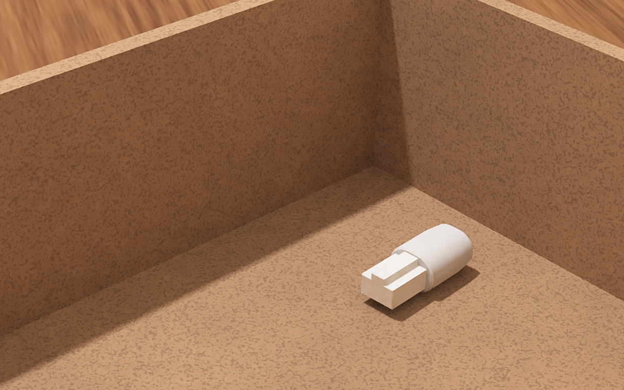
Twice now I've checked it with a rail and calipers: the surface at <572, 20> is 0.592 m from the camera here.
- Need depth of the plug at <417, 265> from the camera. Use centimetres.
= 41.2
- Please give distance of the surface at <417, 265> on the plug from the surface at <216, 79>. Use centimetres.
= 7.8
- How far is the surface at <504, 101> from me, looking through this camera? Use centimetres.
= 42.5
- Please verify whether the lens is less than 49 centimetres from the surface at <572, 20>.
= No.
